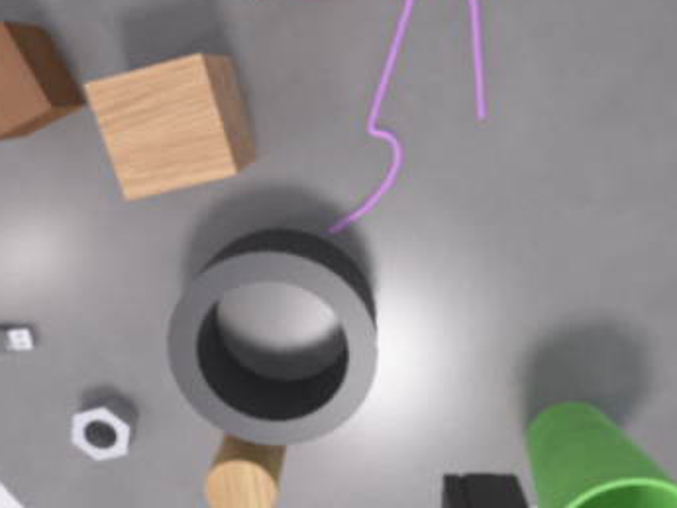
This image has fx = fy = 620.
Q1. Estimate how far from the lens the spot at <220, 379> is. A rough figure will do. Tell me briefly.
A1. Around 33 centimetres.

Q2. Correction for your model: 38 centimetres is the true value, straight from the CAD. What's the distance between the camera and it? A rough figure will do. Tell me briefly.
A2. That's 38 centimetres.

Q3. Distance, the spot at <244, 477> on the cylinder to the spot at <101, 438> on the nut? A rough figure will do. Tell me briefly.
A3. I get 13 centimetres.

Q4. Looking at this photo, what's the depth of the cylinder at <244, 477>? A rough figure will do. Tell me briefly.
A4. Depth: 37 centimetres.

